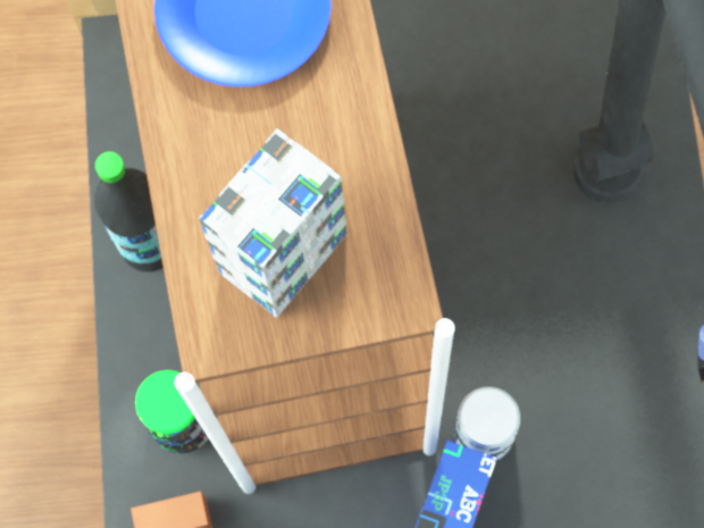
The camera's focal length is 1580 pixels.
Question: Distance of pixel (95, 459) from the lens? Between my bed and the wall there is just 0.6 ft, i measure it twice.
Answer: 8.9 ft

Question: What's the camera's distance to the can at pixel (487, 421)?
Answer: 6.1 ft

